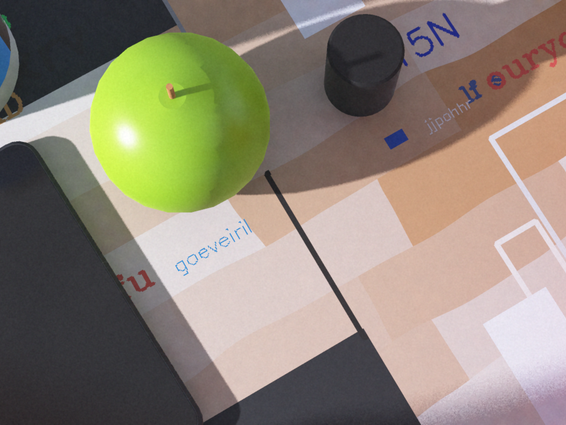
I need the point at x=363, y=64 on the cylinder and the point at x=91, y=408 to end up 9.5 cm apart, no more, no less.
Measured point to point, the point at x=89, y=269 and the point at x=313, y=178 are 10.1 cm apart.
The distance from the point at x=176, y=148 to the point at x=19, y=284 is 9.6 cm.
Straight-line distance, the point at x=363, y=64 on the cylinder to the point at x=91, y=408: 17.3 cm.
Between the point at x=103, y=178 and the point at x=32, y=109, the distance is 4.4 cm.
